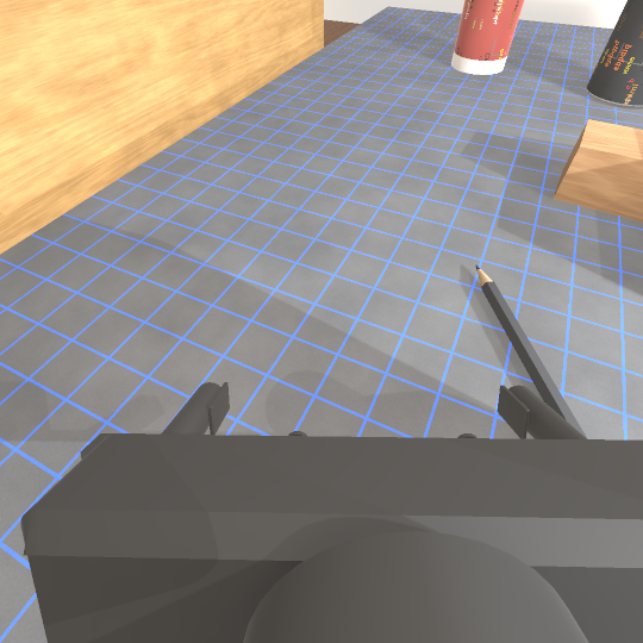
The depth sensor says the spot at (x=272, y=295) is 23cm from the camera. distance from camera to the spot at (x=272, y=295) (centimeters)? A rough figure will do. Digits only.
23
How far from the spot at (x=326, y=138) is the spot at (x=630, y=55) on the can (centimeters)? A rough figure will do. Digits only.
31
